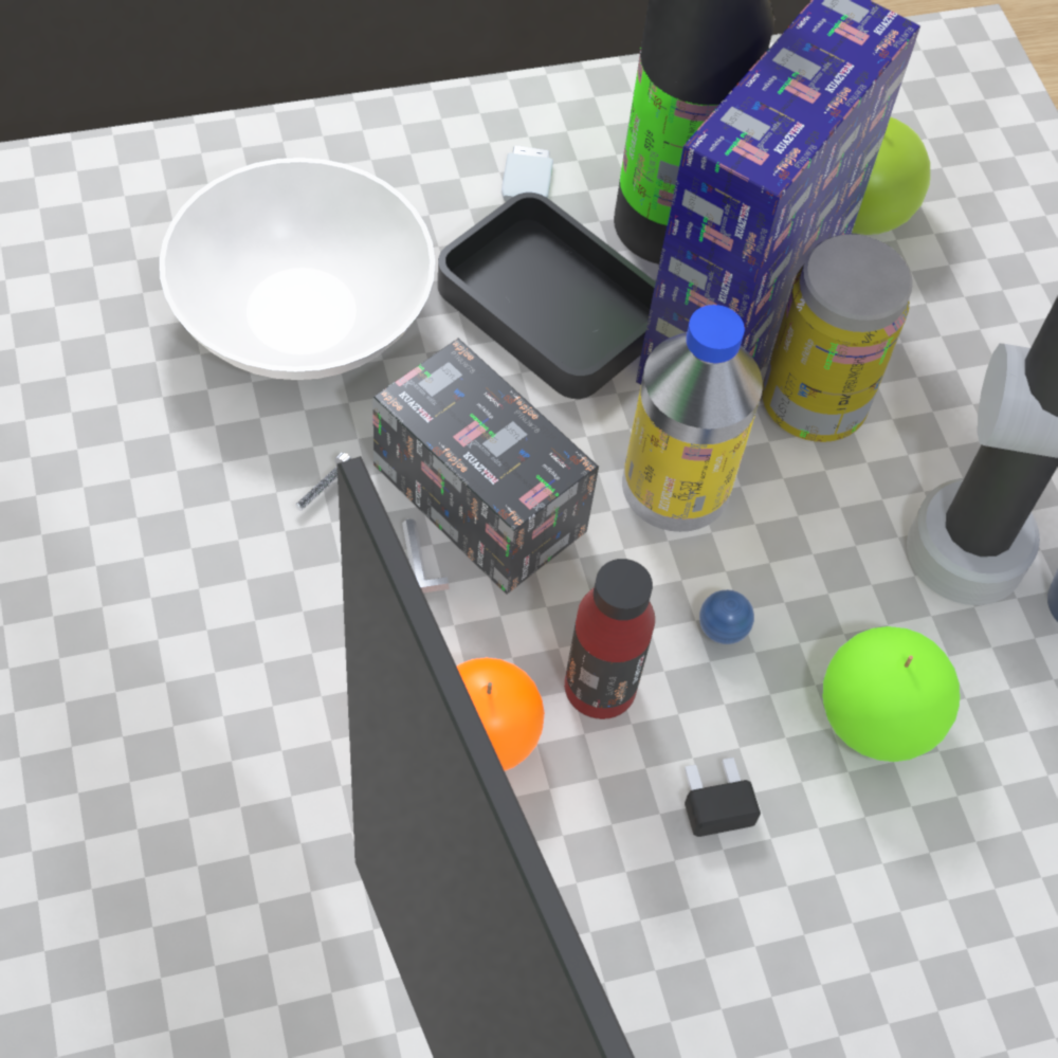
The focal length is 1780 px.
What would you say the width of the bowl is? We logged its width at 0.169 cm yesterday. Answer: Roughly 0.169 m. The 0.169 cm figure must have the wrong number or unit.
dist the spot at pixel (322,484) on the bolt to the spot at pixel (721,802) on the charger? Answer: ~0.307 m.
